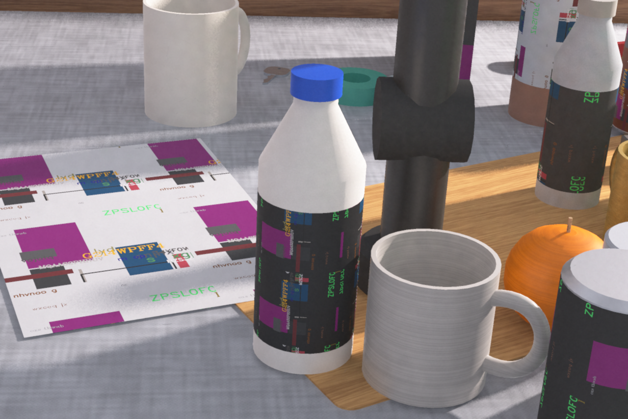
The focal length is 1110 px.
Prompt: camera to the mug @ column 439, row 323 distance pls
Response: around 63.7 cm

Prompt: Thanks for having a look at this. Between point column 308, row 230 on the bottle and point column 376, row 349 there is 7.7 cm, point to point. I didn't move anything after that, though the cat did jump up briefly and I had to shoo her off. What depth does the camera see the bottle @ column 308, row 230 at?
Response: around 59 cm

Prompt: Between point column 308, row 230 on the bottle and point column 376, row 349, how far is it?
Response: 7.7 cm

